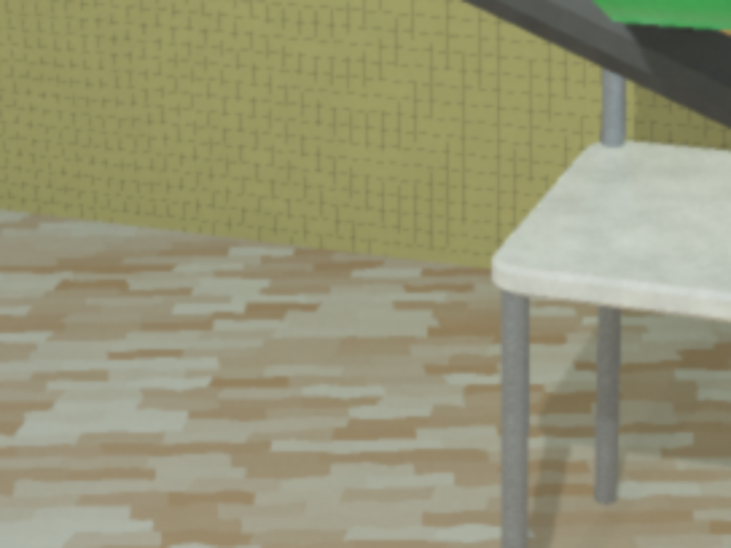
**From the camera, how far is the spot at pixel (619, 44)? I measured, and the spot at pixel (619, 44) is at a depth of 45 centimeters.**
45 centimeters

